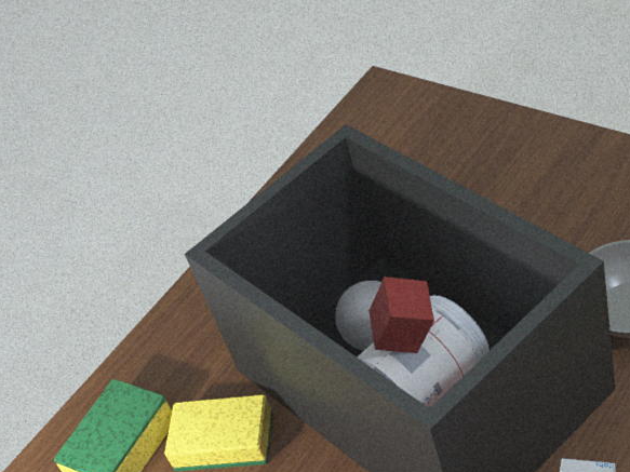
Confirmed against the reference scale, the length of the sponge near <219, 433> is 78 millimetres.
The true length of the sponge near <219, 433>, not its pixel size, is 78 millimetres.
